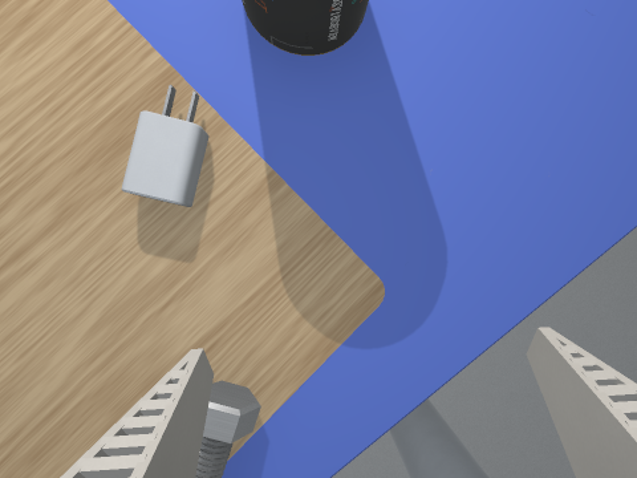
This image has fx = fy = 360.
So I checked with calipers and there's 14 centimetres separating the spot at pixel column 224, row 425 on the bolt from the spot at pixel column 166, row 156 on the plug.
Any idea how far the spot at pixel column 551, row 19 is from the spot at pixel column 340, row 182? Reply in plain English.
The 3D distance between the spot at pixel column 551, row 19 and the spot at pixel column 340, row 182 comes to 17.6 centimetres.
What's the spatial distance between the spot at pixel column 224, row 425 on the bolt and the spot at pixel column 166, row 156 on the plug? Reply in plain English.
The distance from the spot at pixel column 224, row 425 on the bolt to the spot at pixel column 166, row 156 on the plug is 14 centimetres.
